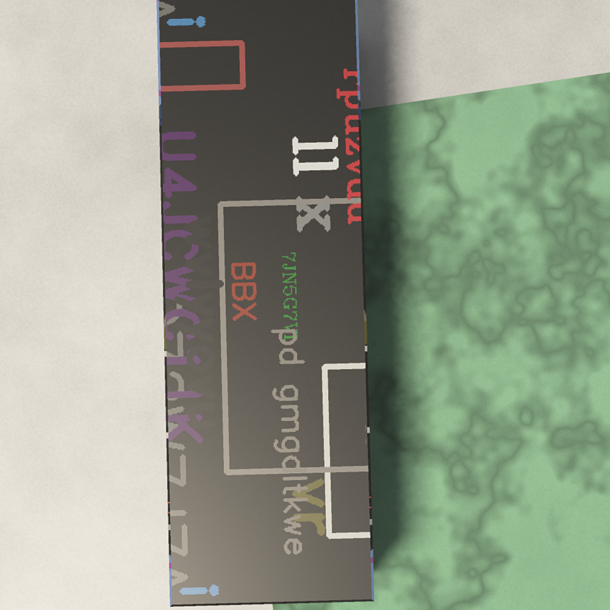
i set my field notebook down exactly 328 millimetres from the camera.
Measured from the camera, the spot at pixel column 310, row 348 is 554 millimetres away.
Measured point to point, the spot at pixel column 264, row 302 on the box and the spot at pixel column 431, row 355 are 94 millimetres apart.
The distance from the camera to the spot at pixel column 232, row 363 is 553 millimetres.
